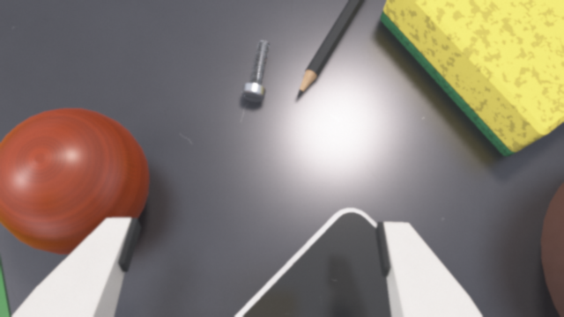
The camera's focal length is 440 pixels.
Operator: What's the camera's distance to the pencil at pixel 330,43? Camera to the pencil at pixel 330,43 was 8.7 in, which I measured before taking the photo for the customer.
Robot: 8.7 in
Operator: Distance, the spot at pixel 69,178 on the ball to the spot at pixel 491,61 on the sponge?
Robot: 6.9 in
